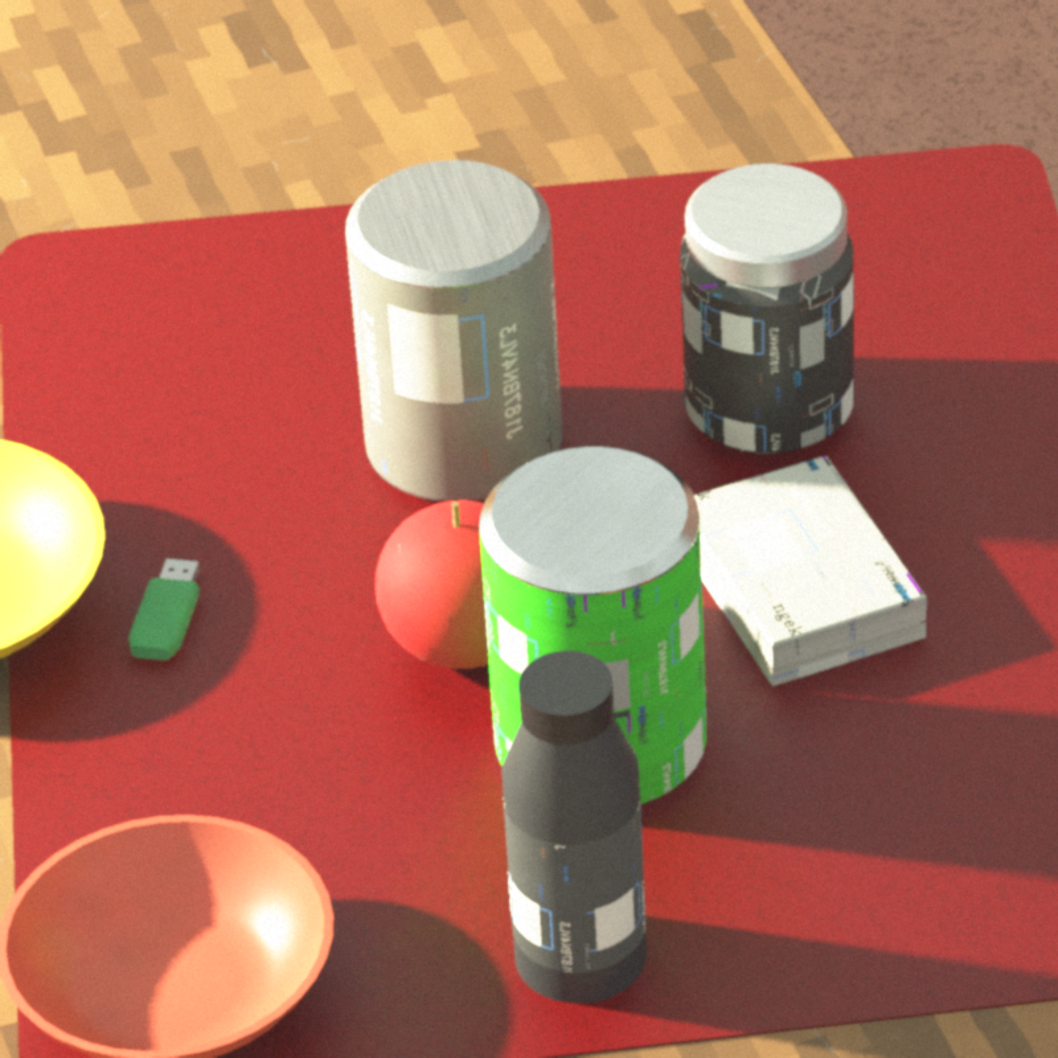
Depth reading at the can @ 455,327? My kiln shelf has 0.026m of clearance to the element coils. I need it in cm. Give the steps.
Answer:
Real size ≈ 12.6 cm
Edge pixels: (445, 160), (463, 501)
Size in pixels = √((463 − 445)² + (501 − 160)²) = 341 px
Focal length ≈ 4640 px
Distance = focal length × real size ÷ size in pixels = 4640 × 12.6 ÷ 341 = 171.4 cm
